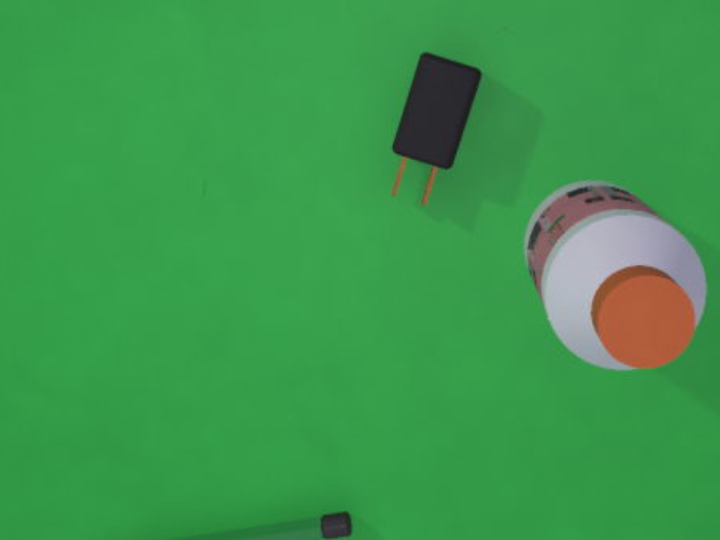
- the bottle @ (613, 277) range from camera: 0.32m.
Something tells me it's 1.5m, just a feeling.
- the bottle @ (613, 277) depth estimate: 0.32m.
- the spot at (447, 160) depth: 0.4m.
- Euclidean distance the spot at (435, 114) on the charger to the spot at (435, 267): 0.07m.
